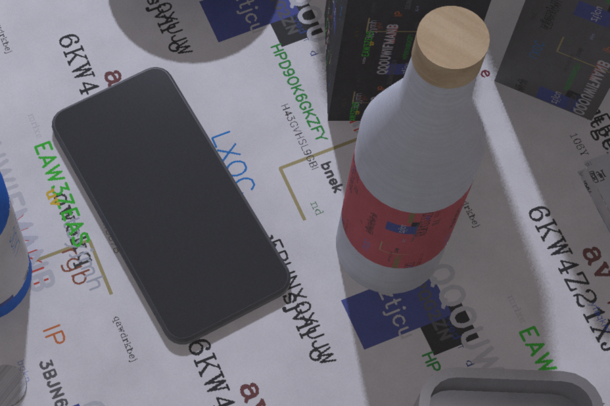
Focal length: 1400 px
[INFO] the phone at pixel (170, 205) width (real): 7.8 cm
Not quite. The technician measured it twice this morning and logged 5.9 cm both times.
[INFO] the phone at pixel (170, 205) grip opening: 5.9 cm
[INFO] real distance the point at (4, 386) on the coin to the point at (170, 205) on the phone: 10.4 cm
